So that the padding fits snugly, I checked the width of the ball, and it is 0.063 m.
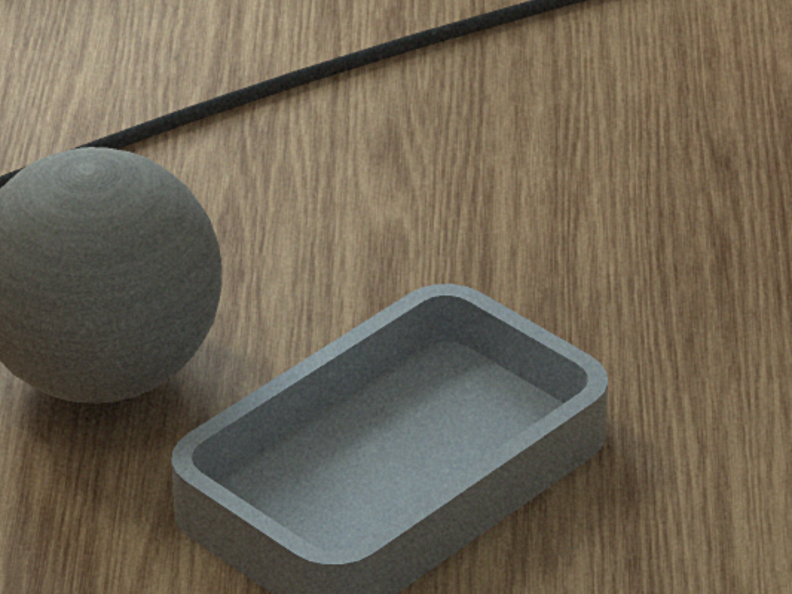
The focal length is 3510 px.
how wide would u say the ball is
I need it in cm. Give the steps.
Real span ≈ 6.3 cm (given)
Answer: 6.3 cm
